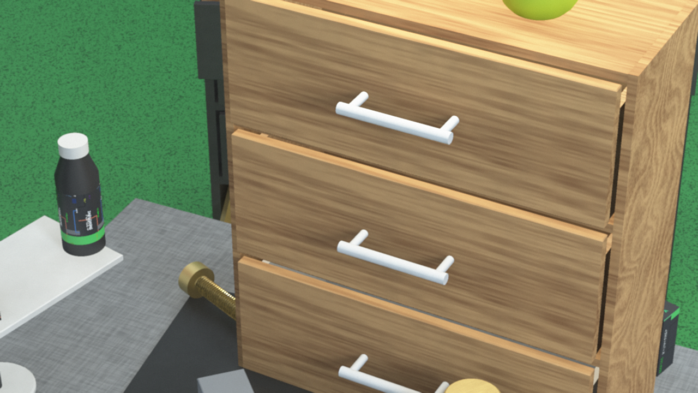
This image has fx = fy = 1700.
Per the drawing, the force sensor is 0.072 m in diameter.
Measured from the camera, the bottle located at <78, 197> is 1.7 m away.
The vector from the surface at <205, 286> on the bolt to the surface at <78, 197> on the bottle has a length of 0.2 m.
